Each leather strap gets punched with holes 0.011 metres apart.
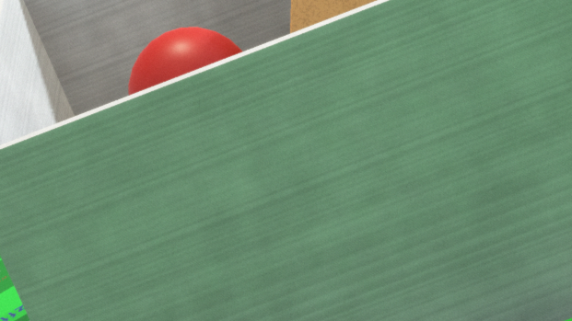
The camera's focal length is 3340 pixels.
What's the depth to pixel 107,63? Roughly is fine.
about 1.8 metres

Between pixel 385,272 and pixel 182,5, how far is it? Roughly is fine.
about 0.3 metres

